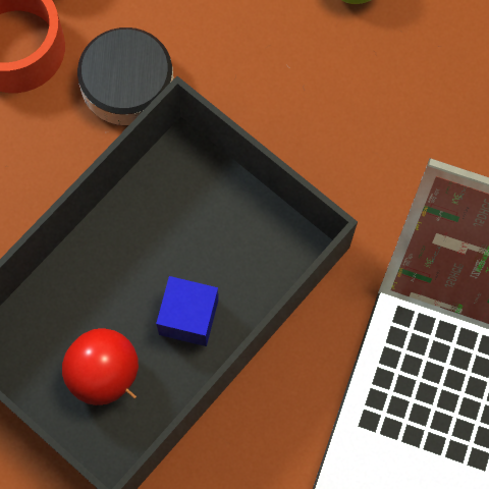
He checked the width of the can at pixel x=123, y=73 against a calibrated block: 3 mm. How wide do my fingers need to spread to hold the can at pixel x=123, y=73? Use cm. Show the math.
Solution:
3 mm can't be right, so I'll go by the picture.
Distance from the camera ~ 110.9 cm
Opposite edges: (88, 104), (155, 37)
Span in pixels = sqrt((155 - 88)**2 + (104 - 37)**2) = 95 px
Focal length ~ 1240 px
True span = distance from the camera * span in pixels / focal length = 110.9 * 95 / 1240 = 8.5 cm
